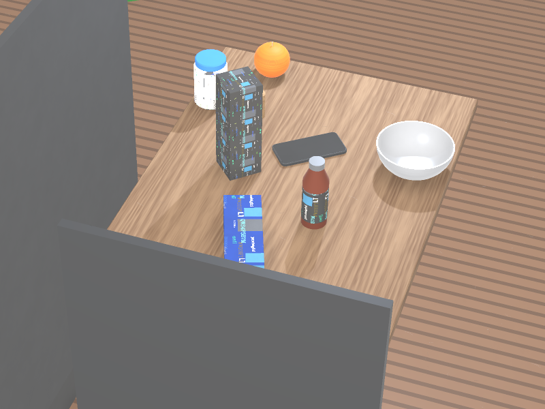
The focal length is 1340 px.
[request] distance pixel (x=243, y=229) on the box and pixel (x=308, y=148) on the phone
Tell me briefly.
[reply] It's about 0.36 m.
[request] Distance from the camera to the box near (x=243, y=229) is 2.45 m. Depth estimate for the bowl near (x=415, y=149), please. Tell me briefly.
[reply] The camera is 2.74 m from the bowl near (x=415, y=149).
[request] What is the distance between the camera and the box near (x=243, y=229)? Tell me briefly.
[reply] The stated value is 2.45 m.
